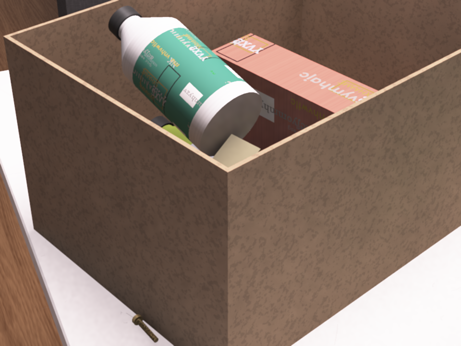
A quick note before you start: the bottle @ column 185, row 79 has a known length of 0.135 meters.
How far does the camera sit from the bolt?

0.644 meters

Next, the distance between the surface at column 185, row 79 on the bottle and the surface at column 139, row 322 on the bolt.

0.185 meters

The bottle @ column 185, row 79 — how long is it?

0.135 meters

